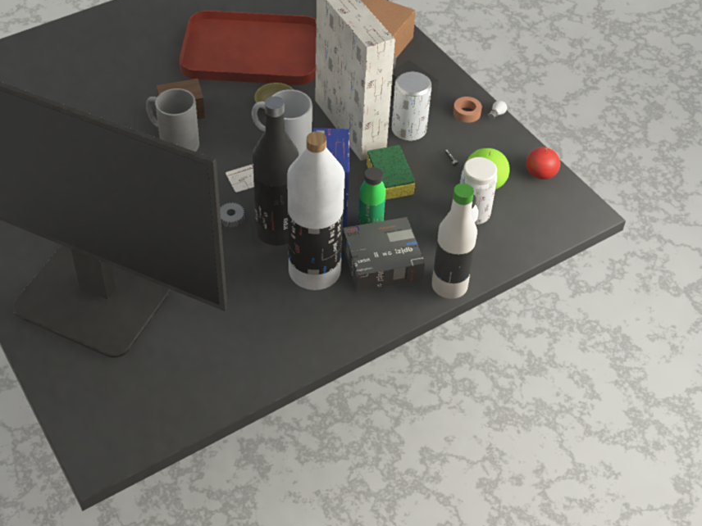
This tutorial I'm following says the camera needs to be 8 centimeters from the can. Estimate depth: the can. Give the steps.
Physical span ≈ 13.3 cm
Endpoints: (407, 140), (414, 72)
Apparent span = √((414 − 407)² + (140 − 72)²) = 68 px
Focal length ≈ 1110 px
Distance from the camera = focal length × physical span ÷ apparent span = 1110 × 13.3 ÷ 68 = 217.1 cm
